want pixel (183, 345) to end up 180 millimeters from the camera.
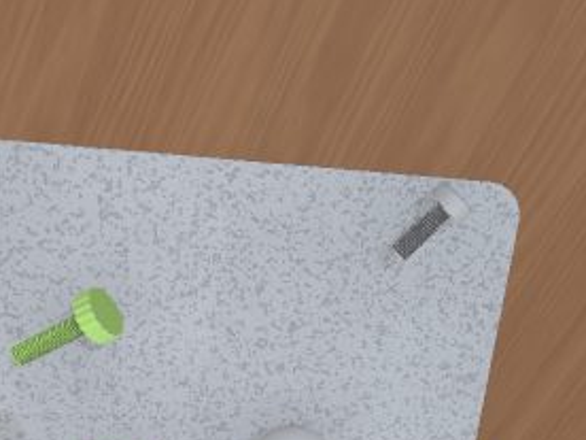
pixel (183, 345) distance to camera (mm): 245
